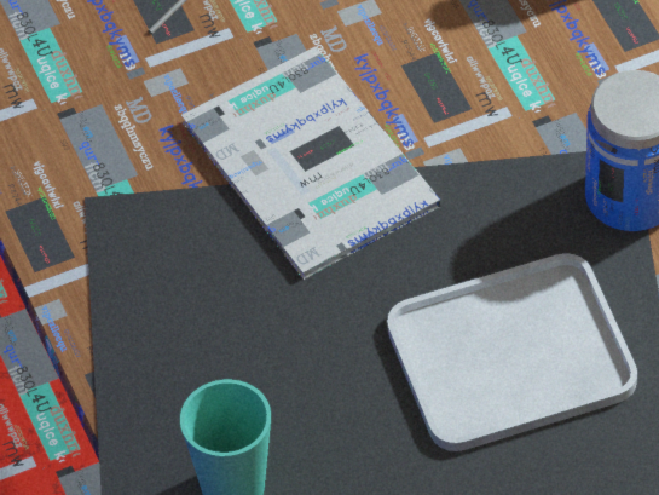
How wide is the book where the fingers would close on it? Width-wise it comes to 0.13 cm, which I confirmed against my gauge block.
Roughly 0.13 m. The 0.13 cm figure must have the wrong number or unit.
